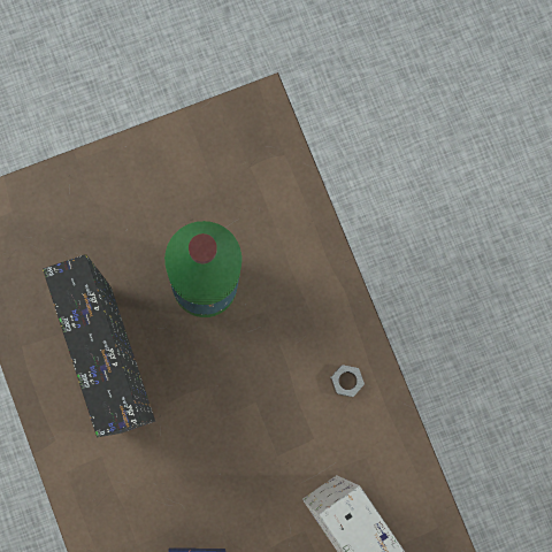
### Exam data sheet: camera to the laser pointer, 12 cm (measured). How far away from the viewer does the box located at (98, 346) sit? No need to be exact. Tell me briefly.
110 cm.

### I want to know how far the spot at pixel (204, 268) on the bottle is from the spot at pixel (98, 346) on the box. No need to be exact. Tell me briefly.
Estimated: 14 cm.

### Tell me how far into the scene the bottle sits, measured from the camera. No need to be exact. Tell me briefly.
Roughly 111 cm from the viewpoint.

